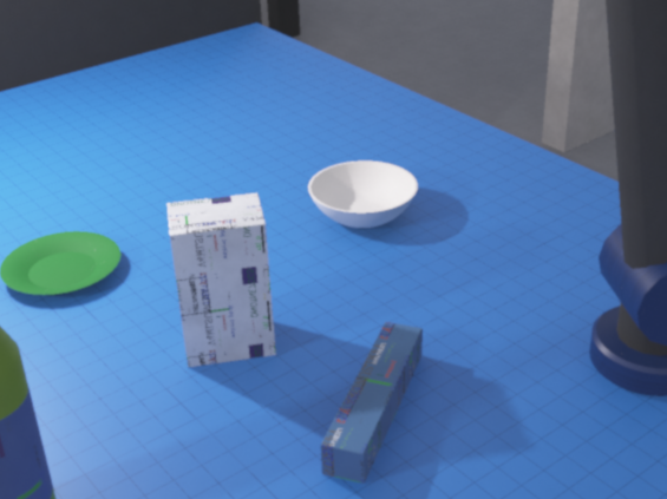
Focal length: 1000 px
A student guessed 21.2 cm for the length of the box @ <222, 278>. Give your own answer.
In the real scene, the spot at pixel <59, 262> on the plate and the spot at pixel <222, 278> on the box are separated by 32.3 cm, point to point.
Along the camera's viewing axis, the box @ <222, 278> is 100.8 cm out.
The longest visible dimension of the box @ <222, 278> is 17.5 cm.
